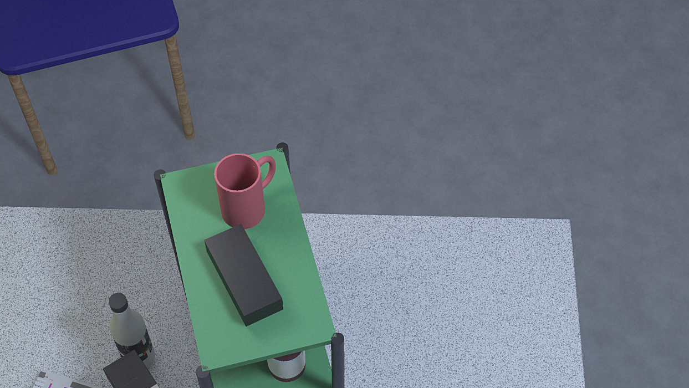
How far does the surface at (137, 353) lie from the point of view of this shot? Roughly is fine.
approximately 201 centimeters
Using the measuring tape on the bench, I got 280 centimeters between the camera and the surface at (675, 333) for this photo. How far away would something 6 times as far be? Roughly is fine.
1680 centimeters
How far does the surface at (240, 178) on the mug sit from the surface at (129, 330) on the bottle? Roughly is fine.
approximately 40 centimeters
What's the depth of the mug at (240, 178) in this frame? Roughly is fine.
approximately 174 centimeters
